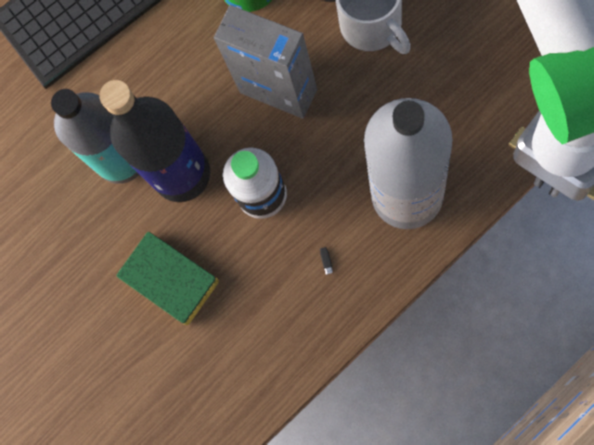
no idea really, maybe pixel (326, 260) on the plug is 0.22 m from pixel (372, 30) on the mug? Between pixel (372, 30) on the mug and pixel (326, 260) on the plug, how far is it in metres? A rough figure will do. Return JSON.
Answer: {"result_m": 0.28}
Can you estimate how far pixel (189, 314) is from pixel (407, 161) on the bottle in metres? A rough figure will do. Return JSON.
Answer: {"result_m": 0.37}
